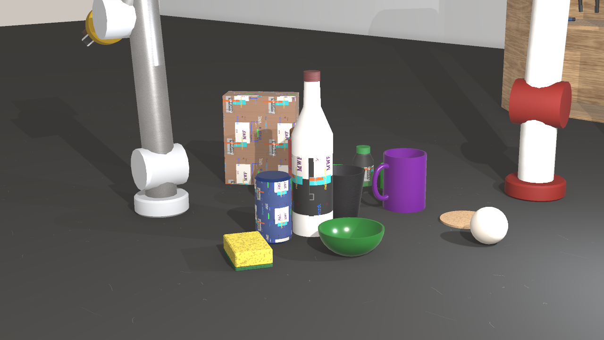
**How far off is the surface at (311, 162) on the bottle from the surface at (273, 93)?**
0.4 m

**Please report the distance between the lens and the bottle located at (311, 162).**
1.54 m

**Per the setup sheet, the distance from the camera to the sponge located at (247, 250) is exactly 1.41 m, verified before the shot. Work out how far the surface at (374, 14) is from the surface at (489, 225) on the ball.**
3.56 m

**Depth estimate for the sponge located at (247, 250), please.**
1.41 m

